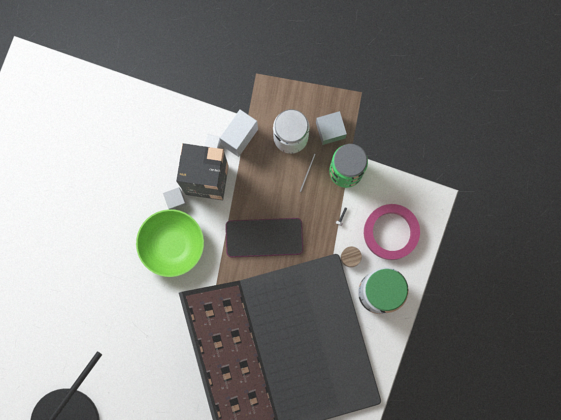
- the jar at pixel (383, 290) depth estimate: 1.9 metres
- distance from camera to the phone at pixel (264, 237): 2 metres
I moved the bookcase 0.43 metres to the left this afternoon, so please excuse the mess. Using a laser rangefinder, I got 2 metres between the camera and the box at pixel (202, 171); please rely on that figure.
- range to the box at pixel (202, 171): 2 metres
